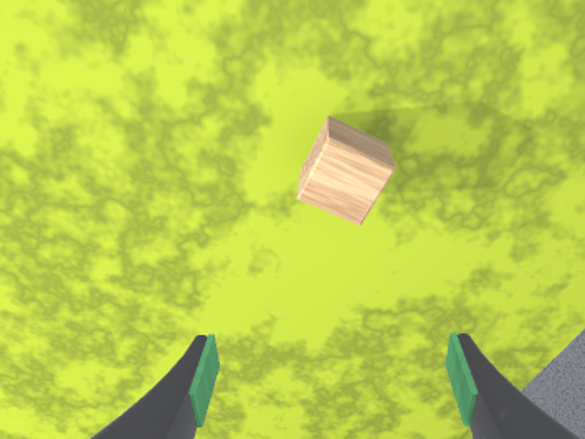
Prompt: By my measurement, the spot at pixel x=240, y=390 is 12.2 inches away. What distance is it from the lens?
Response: 12.2 inches

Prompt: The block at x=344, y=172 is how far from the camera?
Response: 7.2 inches

